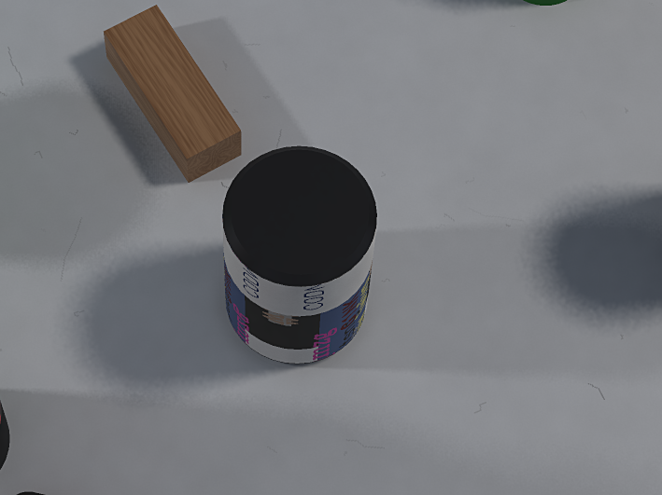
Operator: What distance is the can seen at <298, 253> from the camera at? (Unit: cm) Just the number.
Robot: 99.7
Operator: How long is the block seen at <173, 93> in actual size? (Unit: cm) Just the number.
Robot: 9.5
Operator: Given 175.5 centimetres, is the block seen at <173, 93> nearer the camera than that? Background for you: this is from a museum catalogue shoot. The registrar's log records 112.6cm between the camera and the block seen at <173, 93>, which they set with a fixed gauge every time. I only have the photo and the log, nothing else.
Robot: Yes
